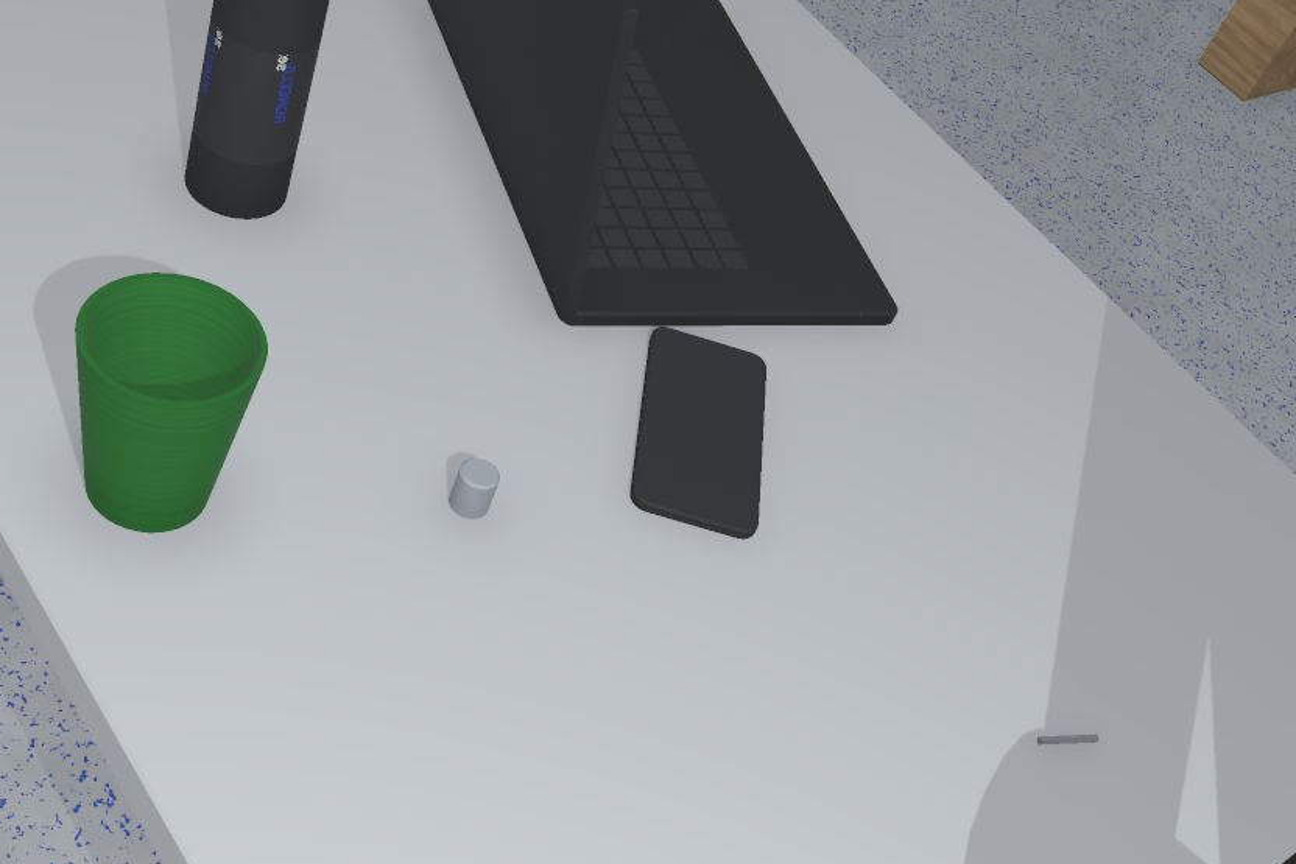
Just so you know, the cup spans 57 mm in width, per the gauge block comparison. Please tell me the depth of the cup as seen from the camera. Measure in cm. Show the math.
Physical span ≈ 5.7 cm, as given
Edge pixels: (79, 407), (250, 396)
Apparent span = √((250 - 79)² + (407 - 396)²) = 171 px
Focal length ≈ 1760 px
Distance = focal length × physical span / apparent span = 1760 × 5.7 / 171 = 58.7 cm
